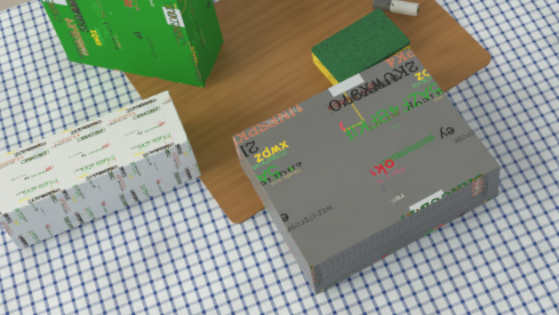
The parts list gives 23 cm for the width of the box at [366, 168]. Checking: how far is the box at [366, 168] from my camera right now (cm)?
112.7 cm.
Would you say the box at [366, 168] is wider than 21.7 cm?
Yes.
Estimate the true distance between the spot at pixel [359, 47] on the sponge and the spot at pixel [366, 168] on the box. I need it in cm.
19 cm.
